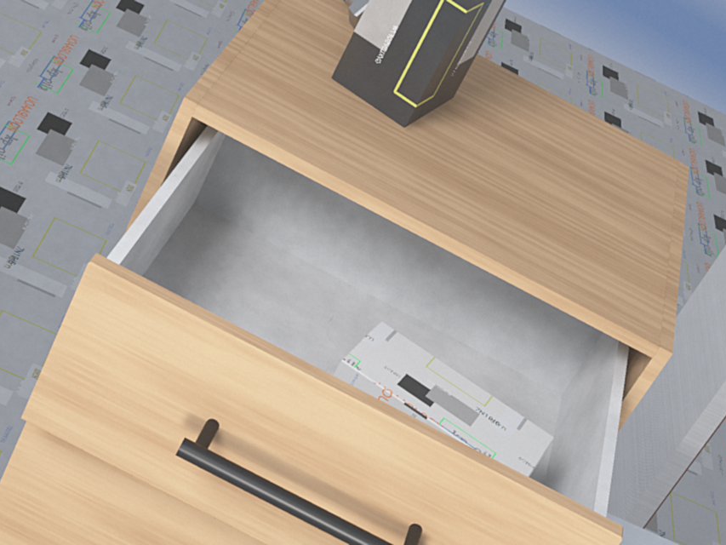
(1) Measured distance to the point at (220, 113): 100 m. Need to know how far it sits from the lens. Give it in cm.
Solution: I think there's been a mix-up: it looks like 103.6 centimeters, not 100 m.
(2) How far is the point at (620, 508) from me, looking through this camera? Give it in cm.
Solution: 282.4 centimeters or so.
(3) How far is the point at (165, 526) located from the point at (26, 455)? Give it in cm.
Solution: 9.3 centimeters or so.
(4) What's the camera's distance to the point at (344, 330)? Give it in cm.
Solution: The camera is 113.9 centimeters from the point at (344, 330).
